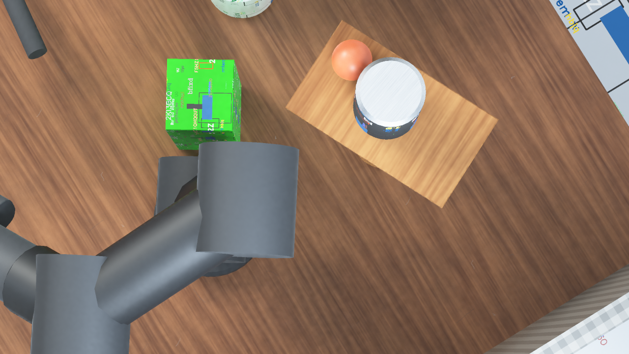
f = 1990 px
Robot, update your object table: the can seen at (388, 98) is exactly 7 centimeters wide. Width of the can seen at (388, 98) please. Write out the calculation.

Physical size ~ 7.0 cm (as stated)
Answer: 7.0 cm
